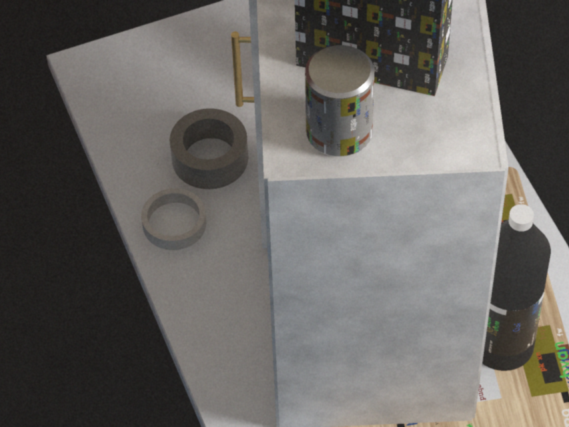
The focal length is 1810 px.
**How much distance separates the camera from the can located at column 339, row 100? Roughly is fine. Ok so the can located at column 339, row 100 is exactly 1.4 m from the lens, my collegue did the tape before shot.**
I'll go with the given 1.4 m.

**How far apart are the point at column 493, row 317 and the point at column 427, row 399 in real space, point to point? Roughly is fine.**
0.1 m

